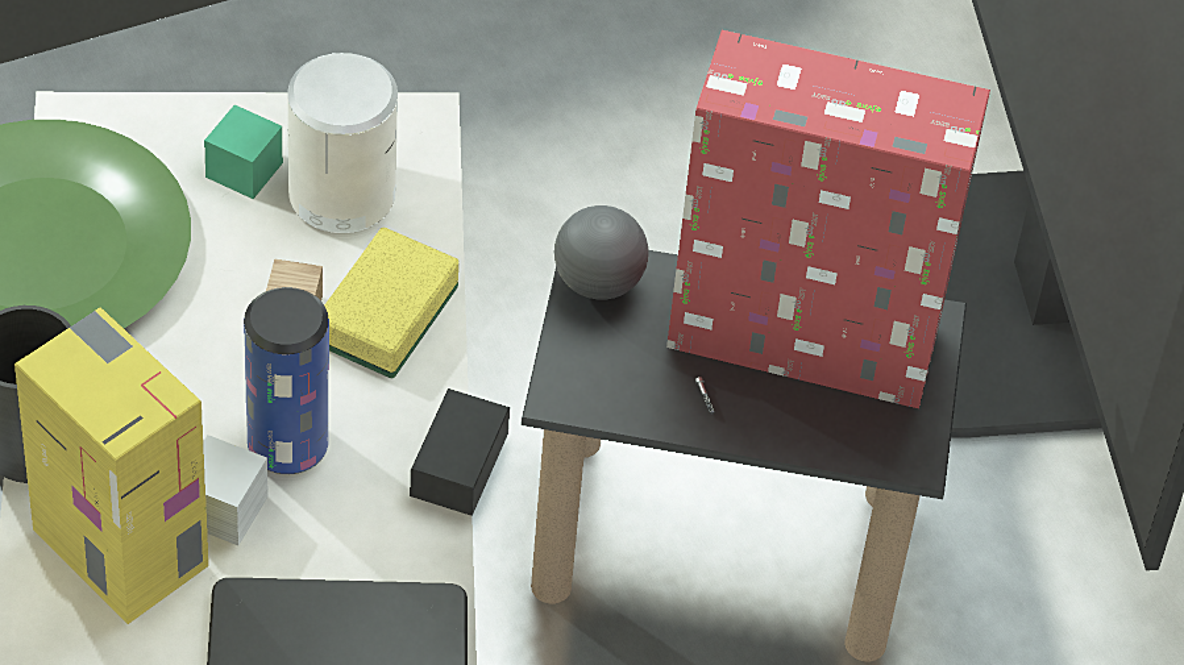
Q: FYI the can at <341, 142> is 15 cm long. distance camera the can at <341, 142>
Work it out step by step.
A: Physical size ≈ 15.0 cm (your figure)
Edges: (342, 53), (342, 232)
Size in the image = 232 - 53 = 179 px
Focal length ≈ 3330 px
Distance = focal length × physical size / size in the image = 3330 × 15.0 / 179 = 279.1 cm
